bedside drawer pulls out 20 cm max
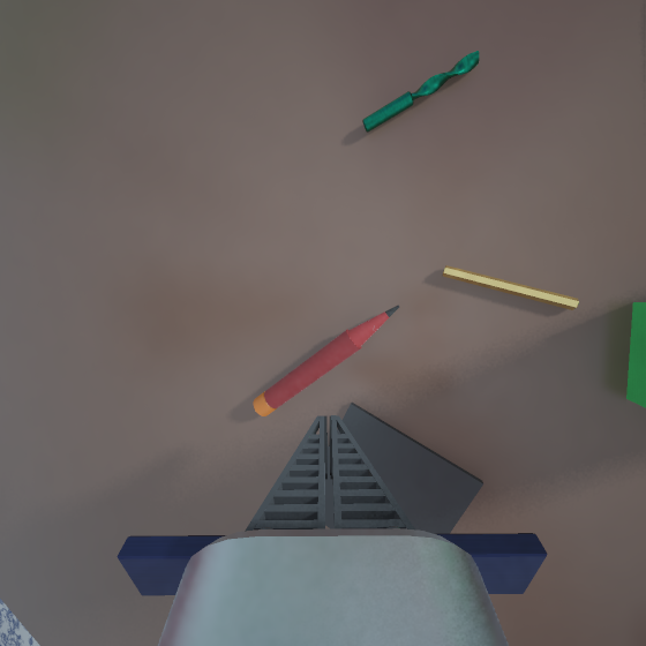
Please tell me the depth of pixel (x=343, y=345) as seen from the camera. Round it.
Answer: 20 cm
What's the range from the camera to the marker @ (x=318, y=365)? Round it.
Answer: 20 cm
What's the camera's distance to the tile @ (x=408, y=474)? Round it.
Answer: 20 cm
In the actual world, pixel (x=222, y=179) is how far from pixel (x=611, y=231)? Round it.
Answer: 26 cm
